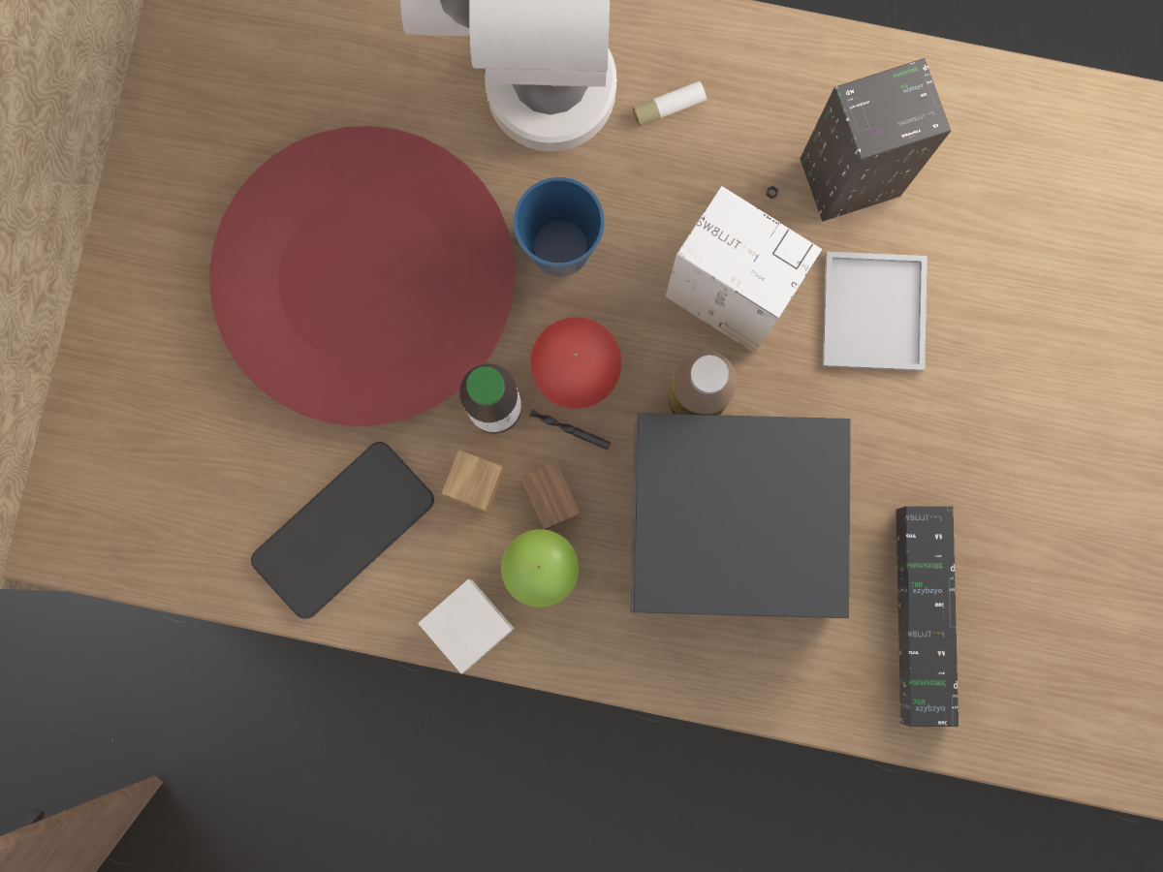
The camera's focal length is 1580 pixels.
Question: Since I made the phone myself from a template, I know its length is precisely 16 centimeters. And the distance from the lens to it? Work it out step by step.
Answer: Physical size = 16.0 cm (from the question)
Edges: (275, 591), (409, 469)
Size in pixels = √((409 - 275)² + (591 - 469)²) = 181 px
Depth = focal length · physical size / size in pixels = 1580 · 16.0 / 181 = 139.7 cm
